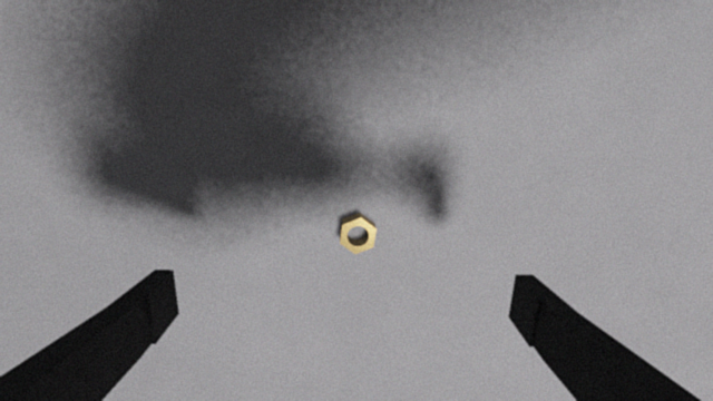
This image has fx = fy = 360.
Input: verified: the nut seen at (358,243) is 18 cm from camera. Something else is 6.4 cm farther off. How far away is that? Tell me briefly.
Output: Going by the figure you gave, it's 24.4 cm.
